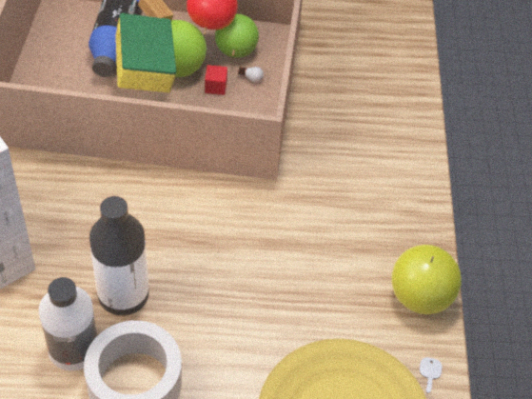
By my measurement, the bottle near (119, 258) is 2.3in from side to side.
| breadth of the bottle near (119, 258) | 2.3in |
